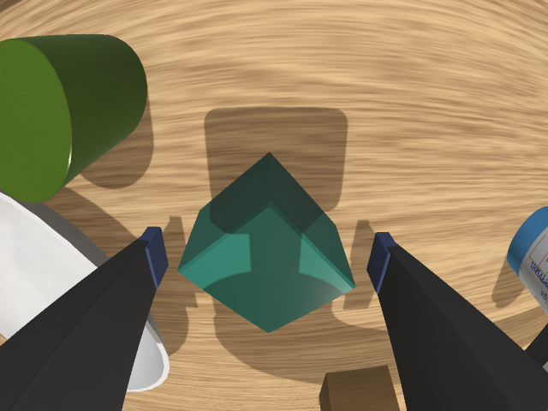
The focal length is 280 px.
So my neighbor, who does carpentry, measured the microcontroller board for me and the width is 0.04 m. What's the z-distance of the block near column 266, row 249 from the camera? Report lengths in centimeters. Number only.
7.9
